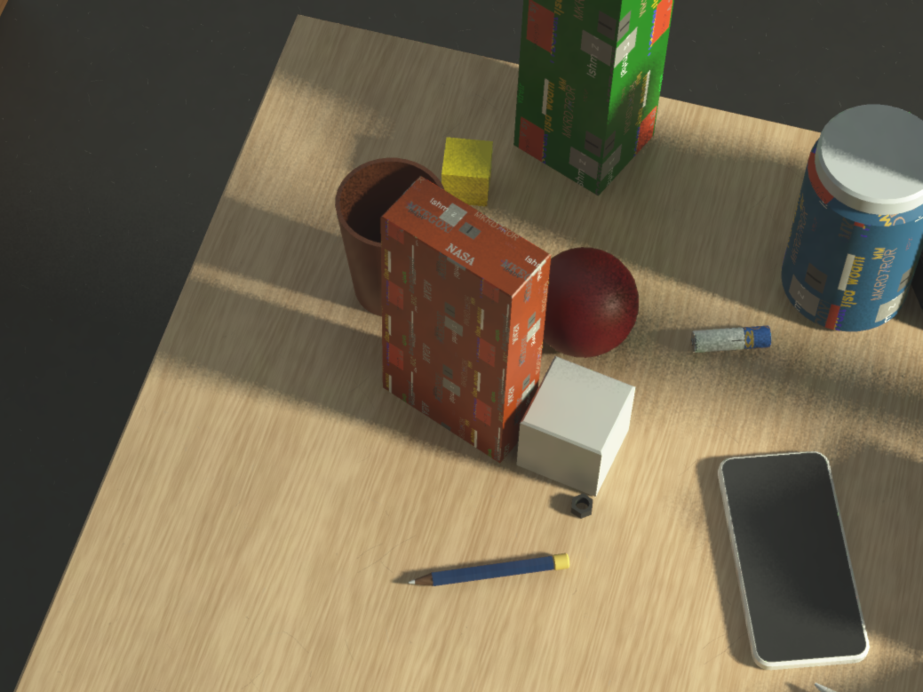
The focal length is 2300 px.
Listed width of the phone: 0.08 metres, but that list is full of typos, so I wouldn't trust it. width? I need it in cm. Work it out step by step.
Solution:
Distance ≈ 140.3 cm
Opposite edges: (736, 571), (847, 549)
Apparent span = √((847 - 736)² + (571 - 549)²) = 113 px
Actual span = distance × apparent span / focal length = 140.3 × 113 / 2300 = 6.9 cm
